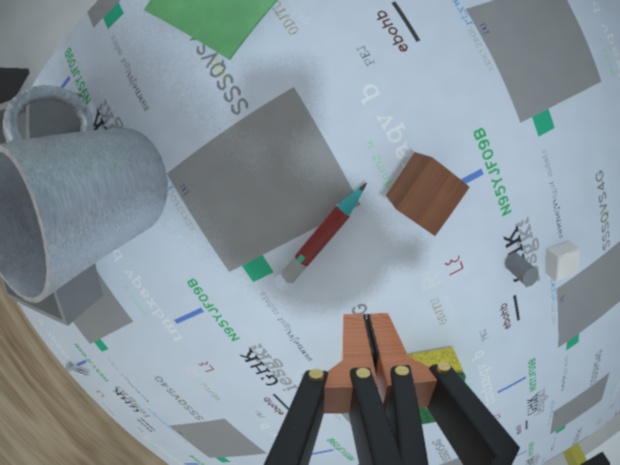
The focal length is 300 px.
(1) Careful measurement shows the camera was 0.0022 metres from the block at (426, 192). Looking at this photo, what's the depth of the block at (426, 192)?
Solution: Roughly 0.148 metres. The 0.0022 metres figure must have the wrong number or unit.
